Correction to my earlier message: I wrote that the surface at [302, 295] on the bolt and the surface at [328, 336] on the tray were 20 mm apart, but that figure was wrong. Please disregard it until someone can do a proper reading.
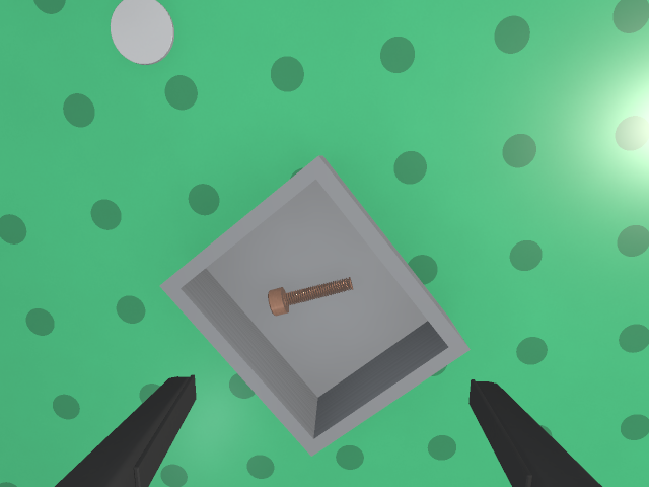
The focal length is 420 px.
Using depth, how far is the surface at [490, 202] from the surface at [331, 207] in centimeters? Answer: 6.7
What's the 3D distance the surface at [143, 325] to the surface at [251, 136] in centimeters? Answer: 10.1
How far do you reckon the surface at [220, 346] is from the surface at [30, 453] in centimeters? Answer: 13.7
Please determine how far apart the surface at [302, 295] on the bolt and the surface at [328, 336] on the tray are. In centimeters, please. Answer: 2.5
